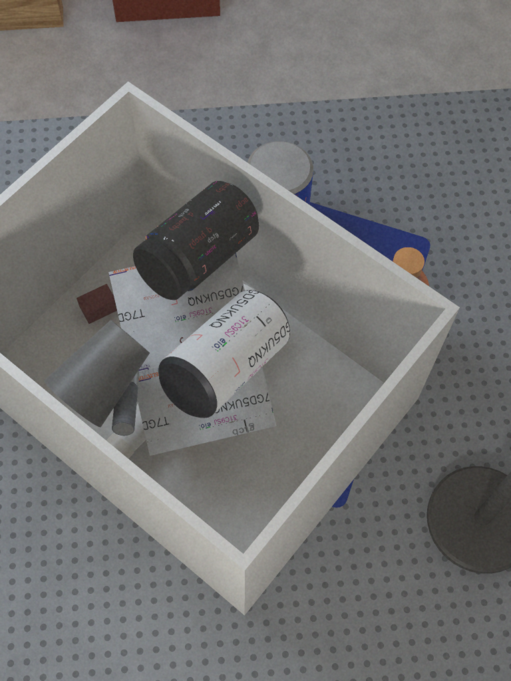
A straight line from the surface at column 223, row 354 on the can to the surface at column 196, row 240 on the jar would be 111 millimetres long.
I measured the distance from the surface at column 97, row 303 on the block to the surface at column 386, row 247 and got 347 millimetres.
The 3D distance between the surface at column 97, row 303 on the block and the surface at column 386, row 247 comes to 347 millimetres.
